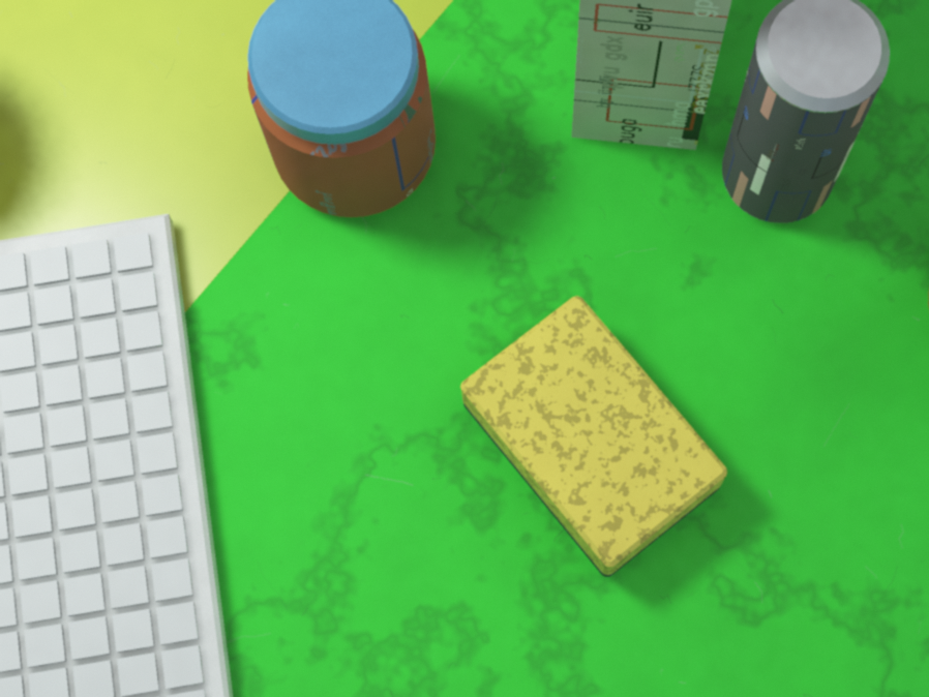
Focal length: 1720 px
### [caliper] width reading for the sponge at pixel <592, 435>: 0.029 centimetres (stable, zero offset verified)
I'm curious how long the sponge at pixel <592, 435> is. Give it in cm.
10.6 centimetres

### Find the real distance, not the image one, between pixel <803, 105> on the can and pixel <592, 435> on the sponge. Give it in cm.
16.8 centimetres

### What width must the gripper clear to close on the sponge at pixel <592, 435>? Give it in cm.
It looks closer to 7 centimetres, so I'd double-check that 0.029 centimetres.

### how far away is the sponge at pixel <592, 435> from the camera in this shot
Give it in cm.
74.5 centimetres

